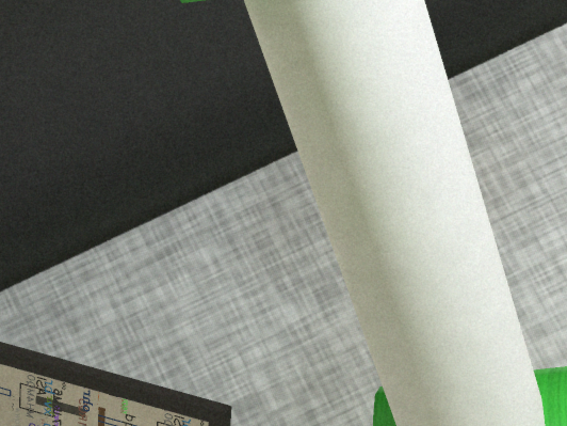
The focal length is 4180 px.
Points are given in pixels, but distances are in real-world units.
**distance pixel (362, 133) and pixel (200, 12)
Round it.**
0.6 m or so.

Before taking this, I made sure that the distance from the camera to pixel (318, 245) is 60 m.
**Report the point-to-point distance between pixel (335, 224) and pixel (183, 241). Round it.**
Around 0.5 m.

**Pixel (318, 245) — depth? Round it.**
That 60 m doesn't fit this picture. I'd estimate 2.4 m.

